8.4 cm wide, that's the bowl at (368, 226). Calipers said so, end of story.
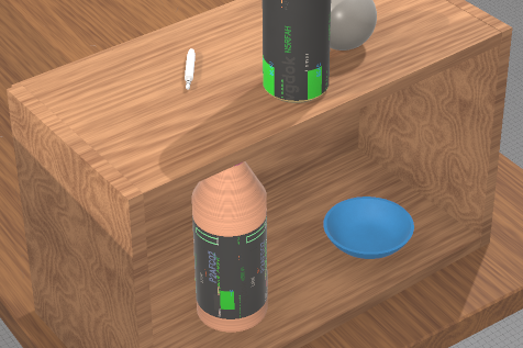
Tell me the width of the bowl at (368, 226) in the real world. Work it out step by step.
Actual size ≈ 8.4 cm (your figure)
Answer: 8.4 cm
